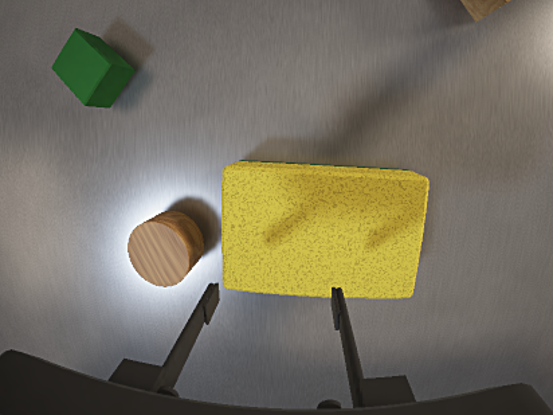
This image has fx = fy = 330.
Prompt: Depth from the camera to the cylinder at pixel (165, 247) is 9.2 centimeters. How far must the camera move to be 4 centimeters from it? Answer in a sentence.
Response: Going by the figure you gave, it's 5.2 centimeters.

